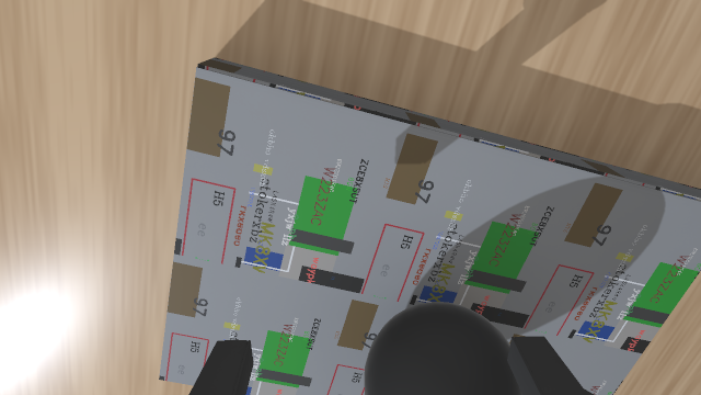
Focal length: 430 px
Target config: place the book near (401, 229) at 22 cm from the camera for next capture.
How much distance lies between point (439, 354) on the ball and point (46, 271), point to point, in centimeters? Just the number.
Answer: 17.6
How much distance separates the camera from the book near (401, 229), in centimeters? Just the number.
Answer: 16.3
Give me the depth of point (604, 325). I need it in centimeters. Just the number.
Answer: 18.4
